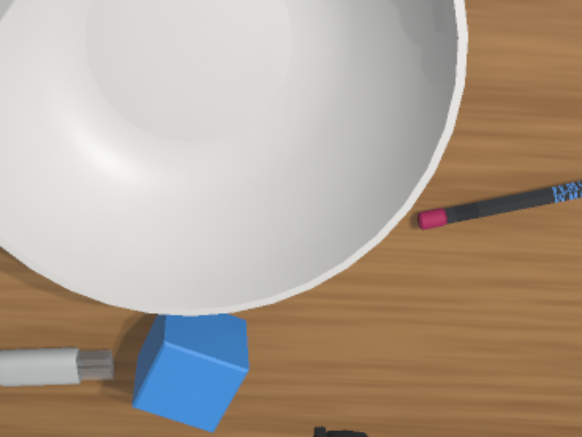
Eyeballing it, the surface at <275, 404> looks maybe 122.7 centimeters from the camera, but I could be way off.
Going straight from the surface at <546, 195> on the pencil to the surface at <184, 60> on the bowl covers 15.3 centimeters.
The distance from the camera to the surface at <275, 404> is 39 centimeters.
